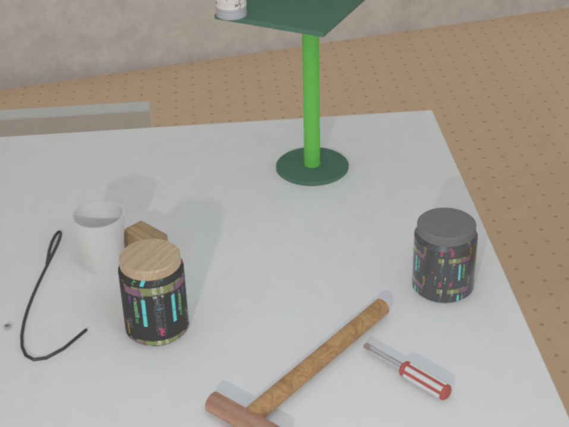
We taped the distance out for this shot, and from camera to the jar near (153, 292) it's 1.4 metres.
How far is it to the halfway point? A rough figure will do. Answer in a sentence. Going by the figure you gave, it's 0.7 metres.
